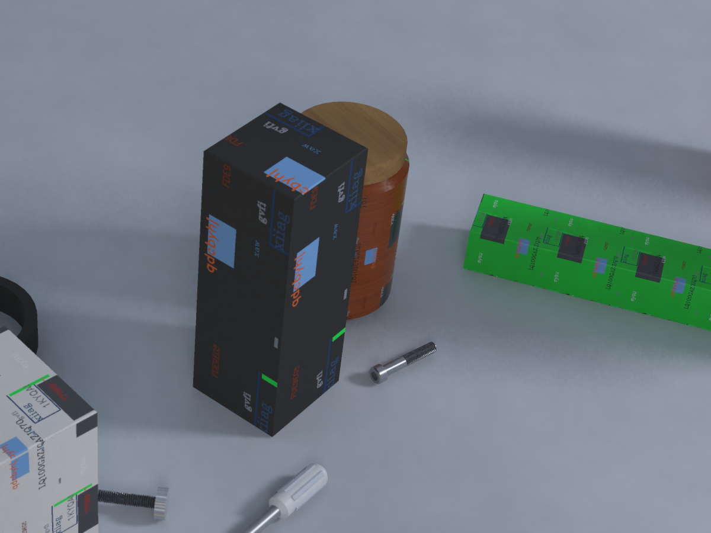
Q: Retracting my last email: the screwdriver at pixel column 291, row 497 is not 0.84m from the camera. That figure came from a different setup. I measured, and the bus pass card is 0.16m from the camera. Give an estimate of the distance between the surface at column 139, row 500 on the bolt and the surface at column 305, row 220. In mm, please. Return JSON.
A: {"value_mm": 196}
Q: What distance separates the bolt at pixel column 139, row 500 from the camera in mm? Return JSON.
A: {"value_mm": 946}
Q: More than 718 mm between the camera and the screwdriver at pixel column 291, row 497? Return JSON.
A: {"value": true}
